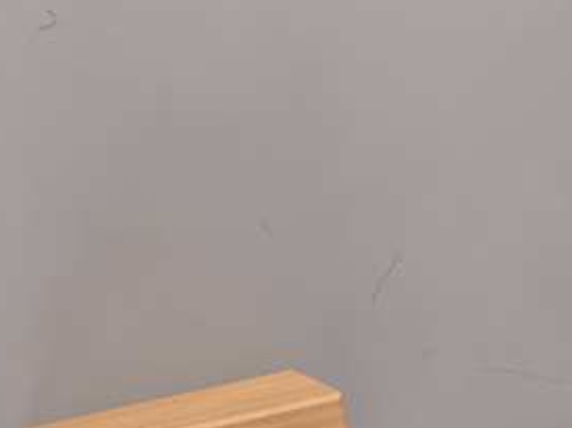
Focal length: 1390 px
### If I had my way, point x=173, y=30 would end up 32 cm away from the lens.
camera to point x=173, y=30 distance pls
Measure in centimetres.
24.4

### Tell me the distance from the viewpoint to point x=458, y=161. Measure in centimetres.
25.4

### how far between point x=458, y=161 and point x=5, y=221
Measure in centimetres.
8.2

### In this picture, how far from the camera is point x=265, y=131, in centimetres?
24.7

